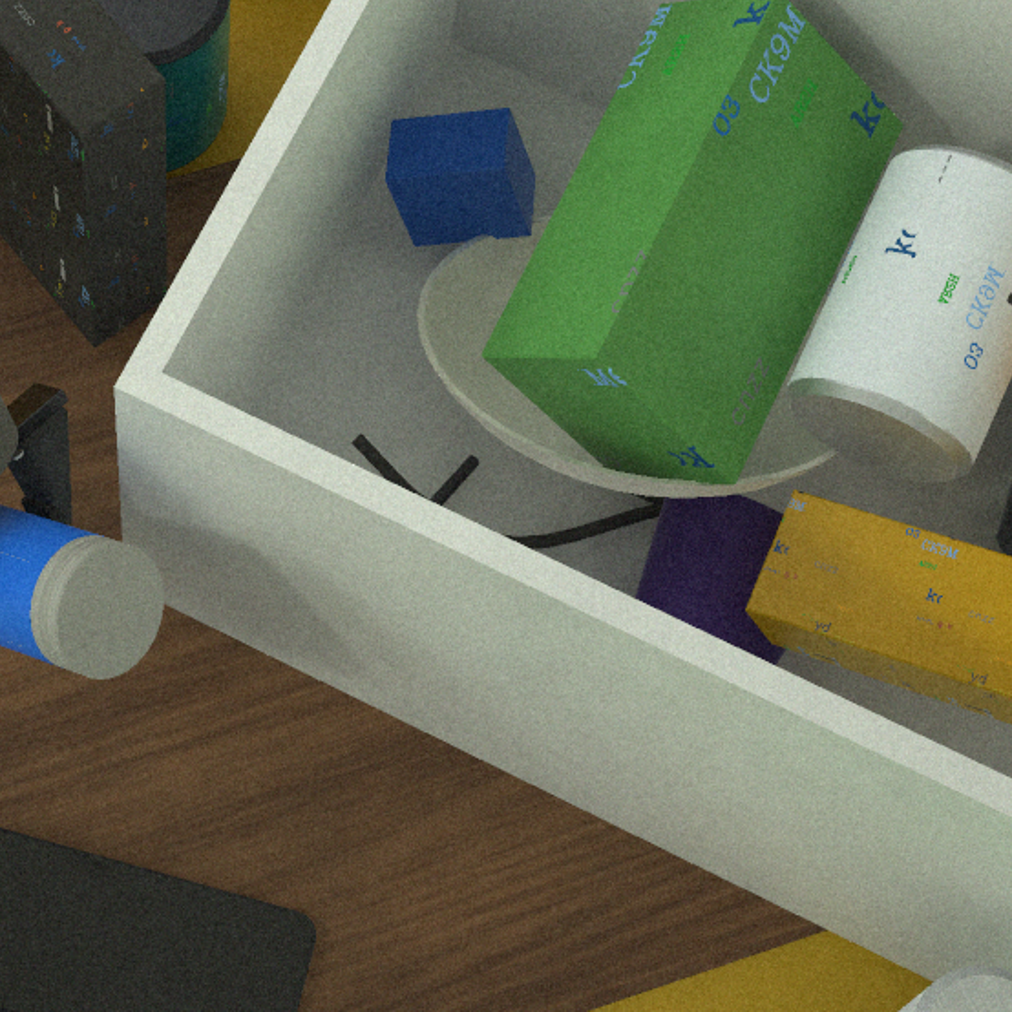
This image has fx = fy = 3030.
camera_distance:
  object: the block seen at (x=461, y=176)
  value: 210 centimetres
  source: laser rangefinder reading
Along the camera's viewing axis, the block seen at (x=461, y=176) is 210 centimetres out.
